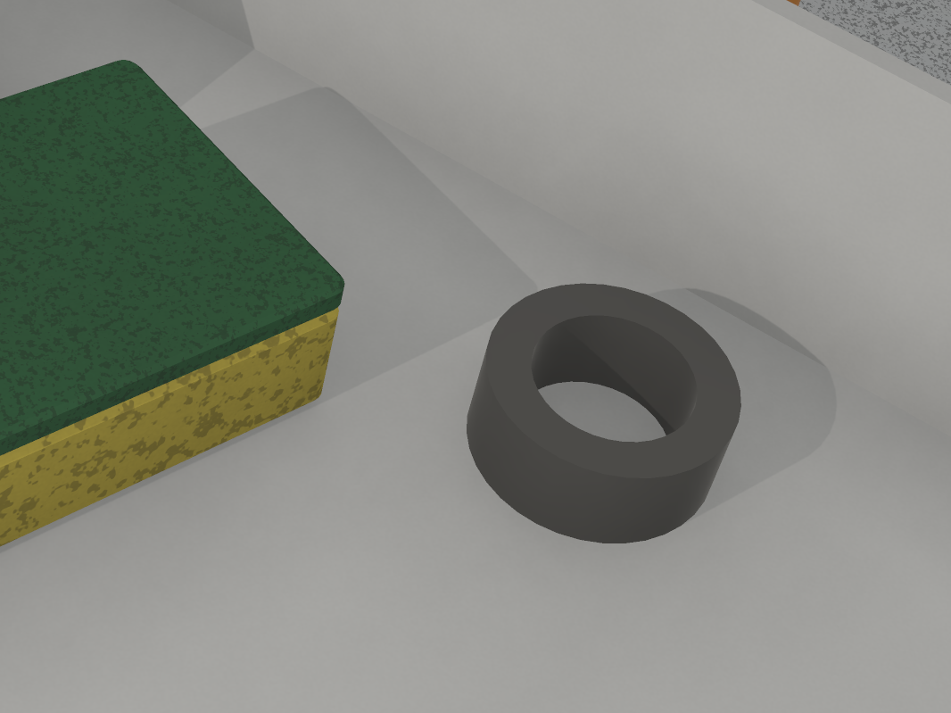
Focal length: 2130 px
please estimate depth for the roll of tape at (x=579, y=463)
0.381 m

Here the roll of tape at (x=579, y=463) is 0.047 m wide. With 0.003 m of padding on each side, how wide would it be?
0.053 m

